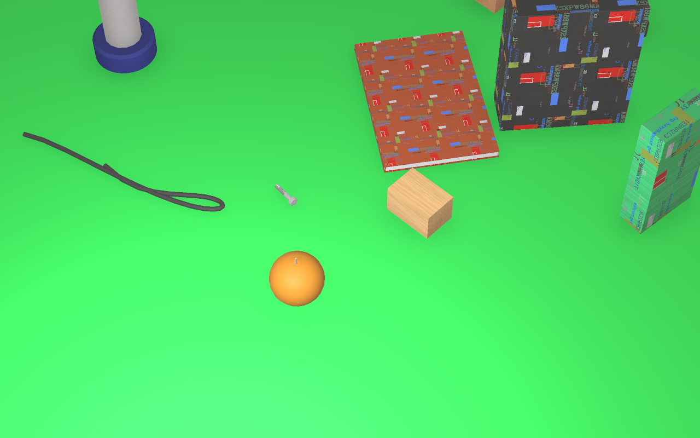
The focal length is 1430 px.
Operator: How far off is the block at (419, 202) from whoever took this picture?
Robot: 175 cm
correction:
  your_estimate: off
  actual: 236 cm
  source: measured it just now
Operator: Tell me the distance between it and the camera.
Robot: 236 cm
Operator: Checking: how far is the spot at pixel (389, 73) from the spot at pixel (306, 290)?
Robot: 53 cm
